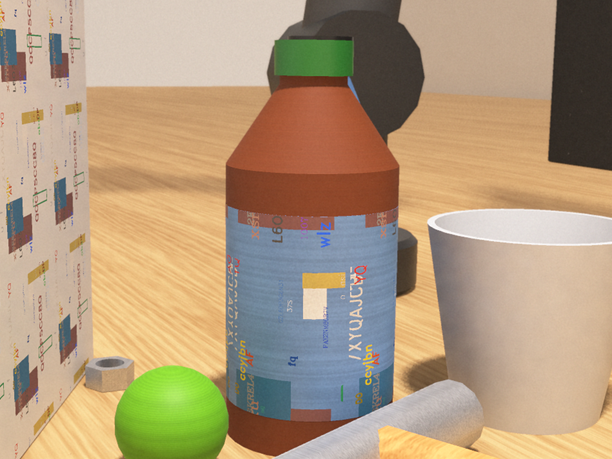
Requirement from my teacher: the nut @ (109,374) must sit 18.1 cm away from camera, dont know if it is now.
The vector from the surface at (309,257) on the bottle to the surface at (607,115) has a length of 31.9 cm.
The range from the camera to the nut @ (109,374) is 42.8 cm.
